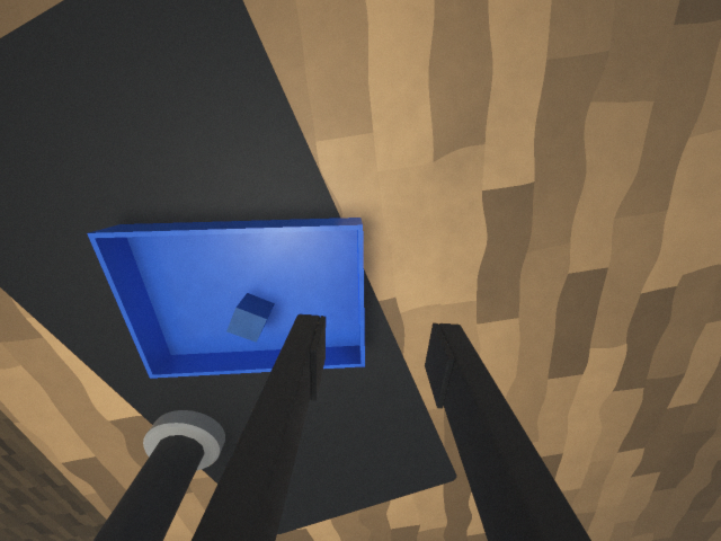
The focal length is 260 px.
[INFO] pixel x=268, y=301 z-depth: 0.266 metres
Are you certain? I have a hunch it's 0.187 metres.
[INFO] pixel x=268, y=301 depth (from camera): 0.266 metres
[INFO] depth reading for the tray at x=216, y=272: 0.252 metres
